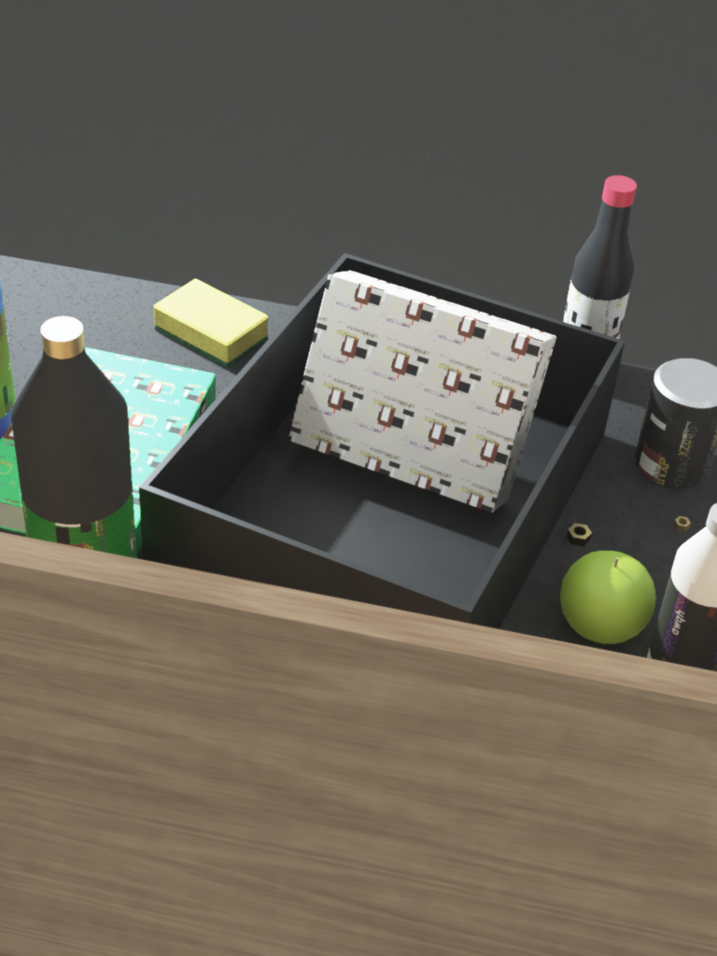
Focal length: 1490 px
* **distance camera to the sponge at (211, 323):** 156cm
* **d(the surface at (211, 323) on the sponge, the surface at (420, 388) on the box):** 29cm
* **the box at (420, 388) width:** 22cm
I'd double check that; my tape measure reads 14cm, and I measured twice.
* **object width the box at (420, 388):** 14cm
